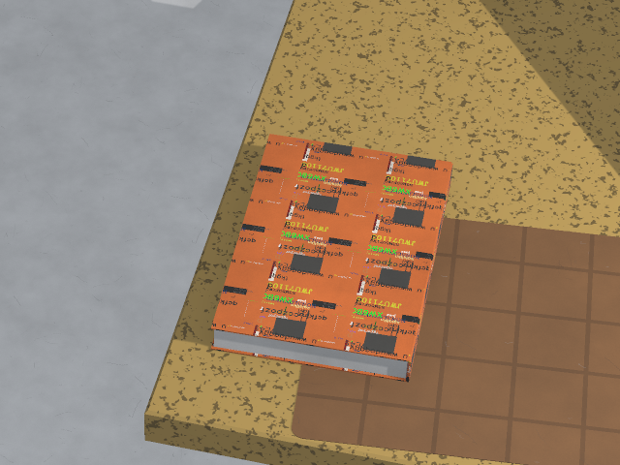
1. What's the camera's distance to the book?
1.47m.
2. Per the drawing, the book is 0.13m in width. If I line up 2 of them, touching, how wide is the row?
0.26m.
